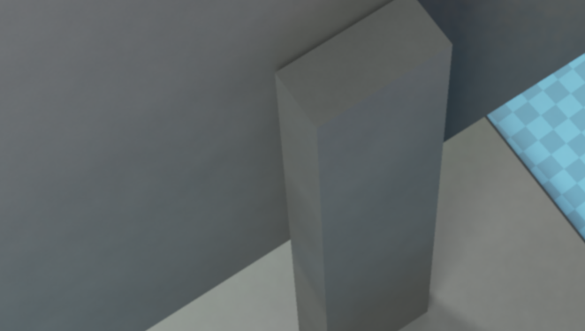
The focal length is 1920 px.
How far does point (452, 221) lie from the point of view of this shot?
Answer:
I'd say 909 millimetres.
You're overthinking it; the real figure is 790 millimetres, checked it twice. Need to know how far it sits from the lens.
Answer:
790 millimetres, as you mentioned.
